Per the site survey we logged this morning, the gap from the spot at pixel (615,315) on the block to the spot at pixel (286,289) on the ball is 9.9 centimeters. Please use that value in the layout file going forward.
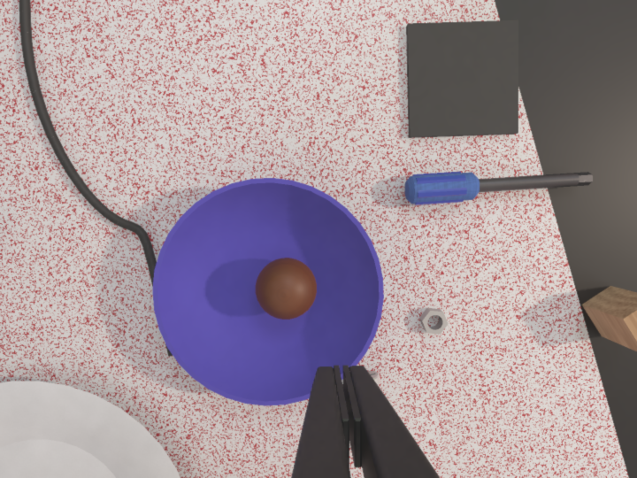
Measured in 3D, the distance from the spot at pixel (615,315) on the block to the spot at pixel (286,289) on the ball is 9.9 centimeters.
